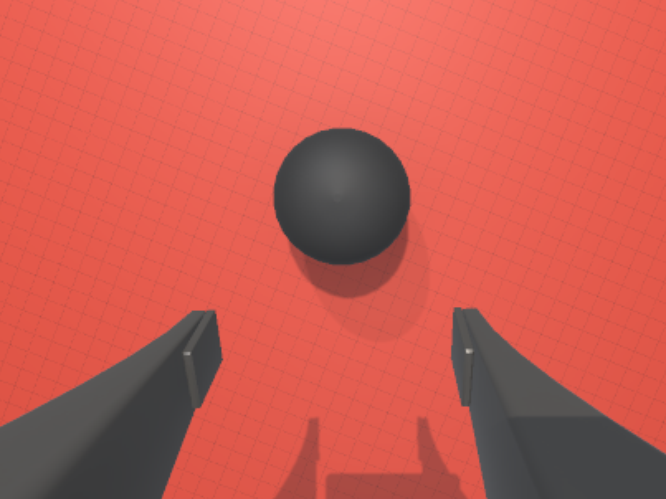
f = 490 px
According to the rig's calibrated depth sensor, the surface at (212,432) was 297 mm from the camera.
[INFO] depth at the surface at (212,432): 297 mm
